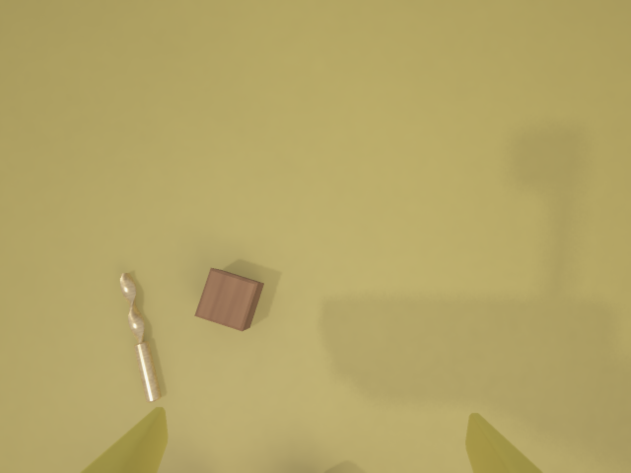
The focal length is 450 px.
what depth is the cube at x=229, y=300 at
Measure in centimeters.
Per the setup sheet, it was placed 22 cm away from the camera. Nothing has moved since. 22
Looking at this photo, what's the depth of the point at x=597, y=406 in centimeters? 23.3
